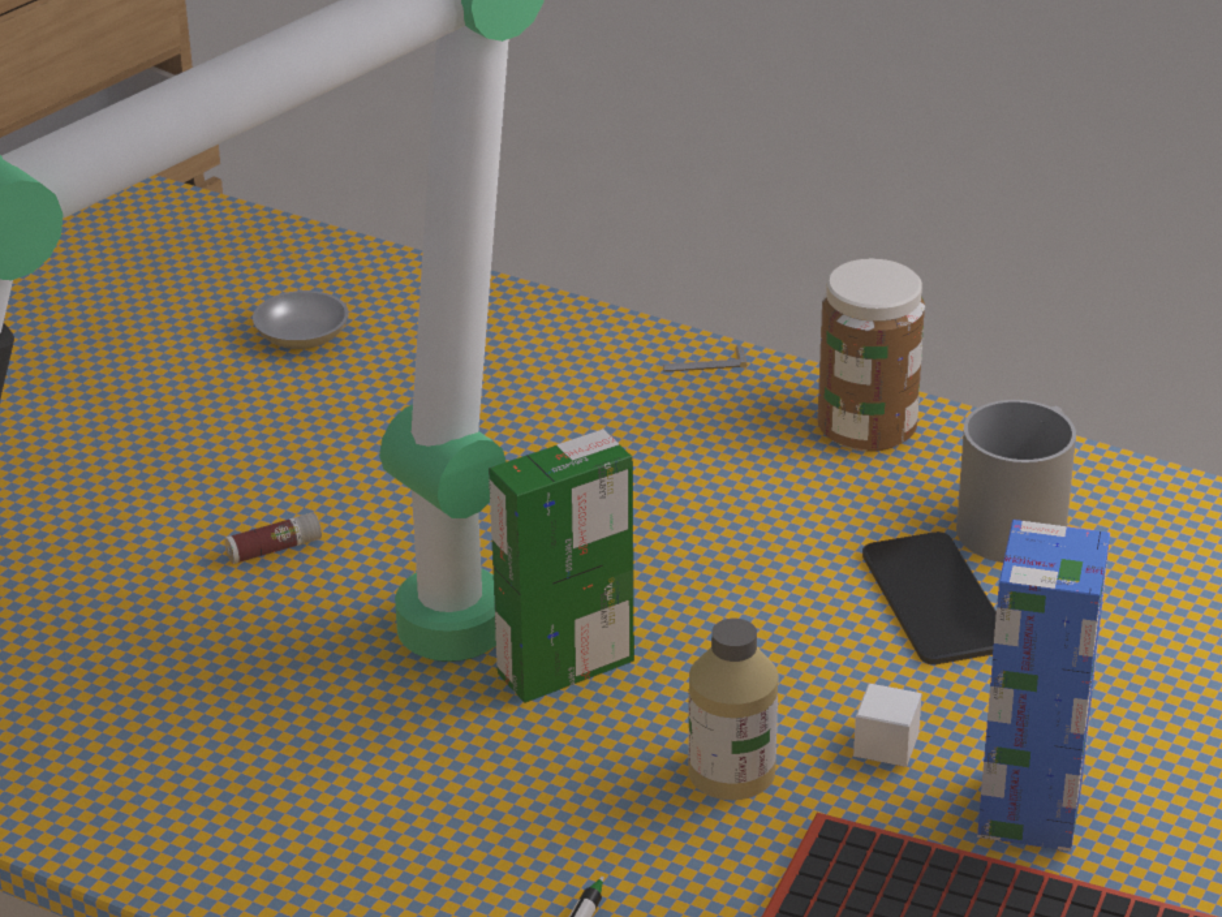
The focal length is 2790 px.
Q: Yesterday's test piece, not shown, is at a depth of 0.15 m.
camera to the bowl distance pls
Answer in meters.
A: approximately 2.38 m
